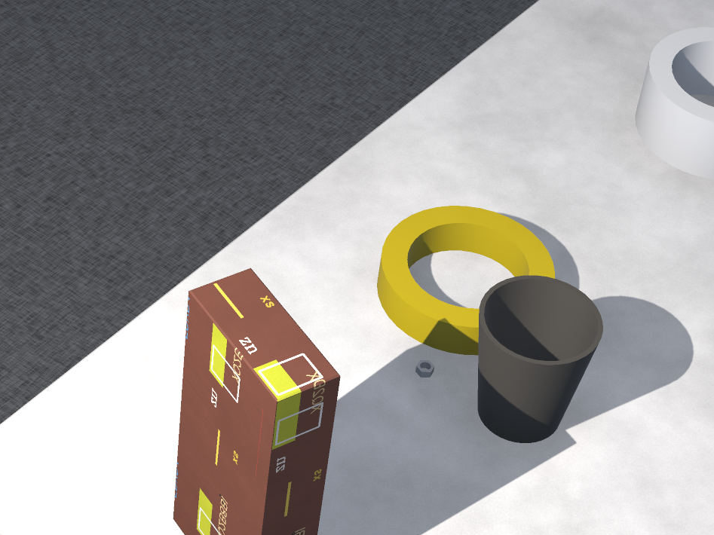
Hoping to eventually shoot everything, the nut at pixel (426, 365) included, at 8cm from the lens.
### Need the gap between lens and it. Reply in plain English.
Depth: 123cm.

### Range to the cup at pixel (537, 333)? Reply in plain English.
Estimated at 121cm.

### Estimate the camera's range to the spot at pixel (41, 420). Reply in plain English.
It's roughly 117cm from the lens.

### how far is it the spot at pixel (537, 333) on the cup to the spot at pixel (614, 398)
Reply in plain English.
It comes to 7cm.

